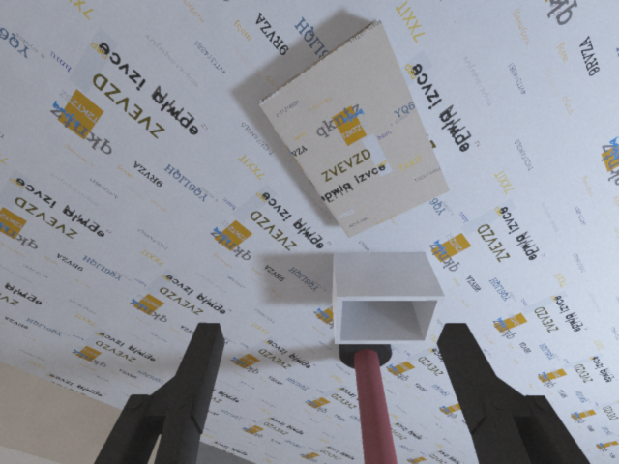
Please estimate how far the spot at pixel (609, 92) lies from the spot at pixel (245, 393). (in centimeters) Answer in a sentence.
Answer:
Going straight from the spot at pixel (609, 92) to the spot at pixel (245, 393) covers 72.5 cm.
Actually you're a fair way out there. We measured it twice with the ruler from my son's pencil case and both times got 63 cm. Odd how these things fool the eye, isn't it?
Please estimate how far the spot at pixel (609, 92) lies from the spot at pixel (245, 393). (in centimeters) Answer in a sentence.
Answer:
The direct distance between the spot at pixel (609, 92) and the spot at pixel (245, 393) works out to 63 cm.
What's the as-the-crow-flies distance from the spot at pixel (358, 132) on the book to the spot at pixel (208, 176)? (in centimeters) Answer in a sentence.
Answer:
A string stretched from the spot at pixel (358, 132) on the book to the spot at pixel (208, 176) would measure 15.4 cm.
